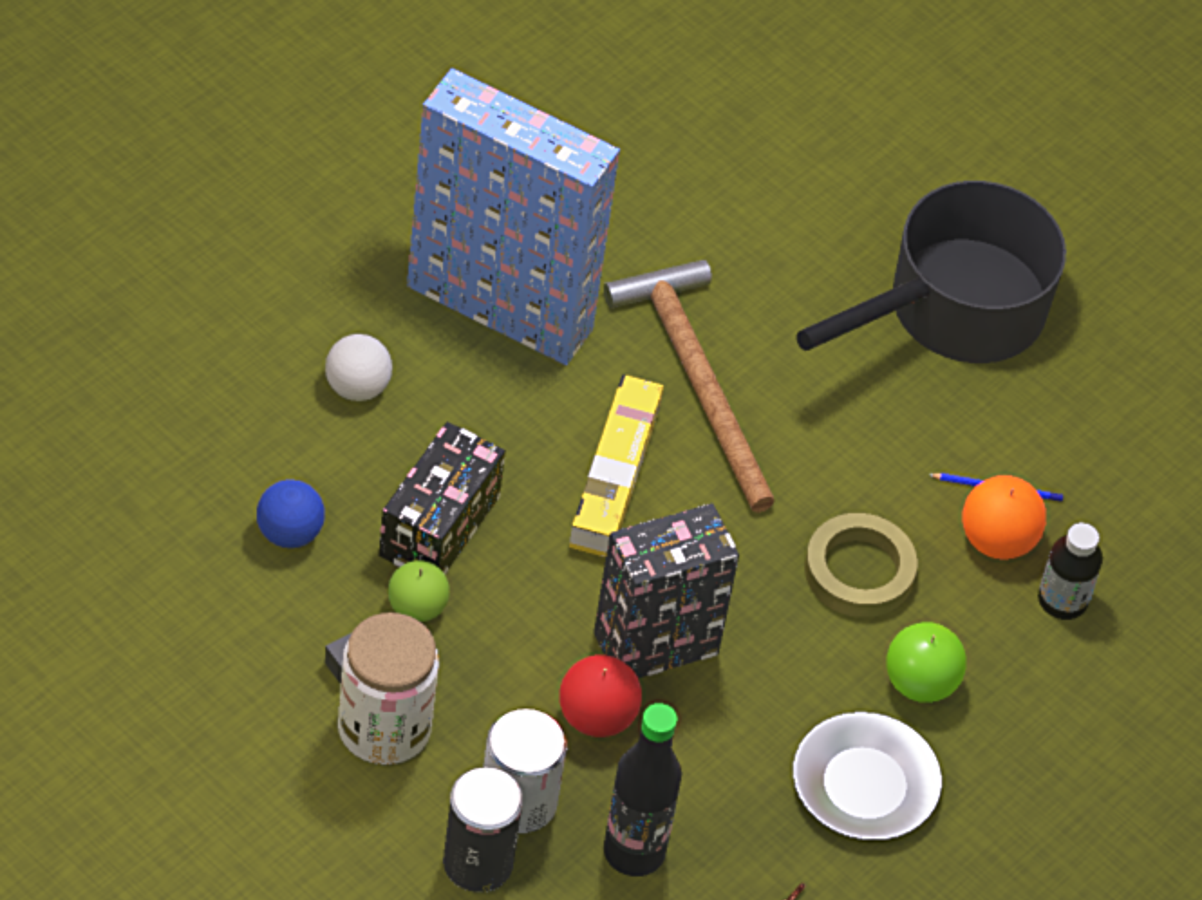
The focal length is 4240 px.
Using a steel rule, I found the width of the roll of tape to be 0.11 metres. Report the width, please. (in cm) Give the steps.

Actual size = 11.0 cm (as stated)
Answer: 11.0 cm
